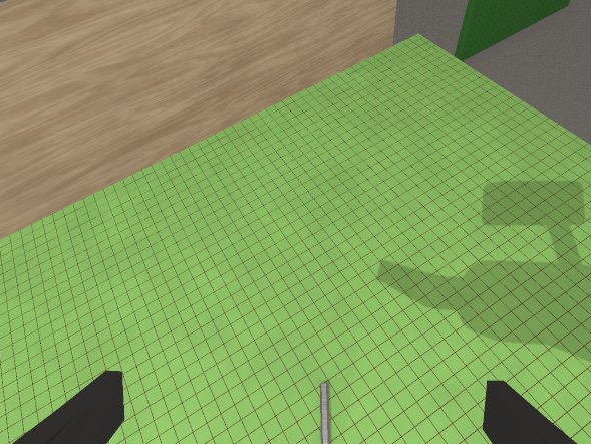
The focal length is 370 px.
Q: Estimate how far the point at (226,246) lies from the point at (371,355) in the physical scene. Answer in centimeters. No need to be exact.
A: 21 centimetres
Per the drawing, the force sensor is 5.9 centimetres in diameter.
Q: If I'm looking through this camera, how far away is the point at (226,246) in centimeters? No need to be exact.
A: 44 centimetres
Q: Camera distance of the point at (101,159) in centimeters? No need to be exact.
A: 57 centimetres
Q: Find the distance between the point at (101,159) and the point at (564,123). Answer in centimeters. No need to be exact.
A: 165 centimetres
